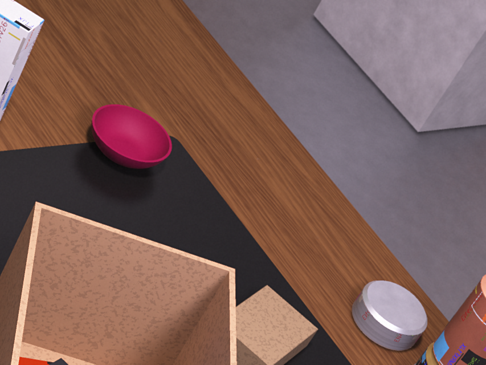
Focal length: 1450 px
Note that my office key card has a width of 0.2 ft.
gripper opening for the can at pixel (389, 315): 0.3 ft
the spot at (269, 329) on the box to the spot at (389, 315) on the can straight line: 0.6 ft
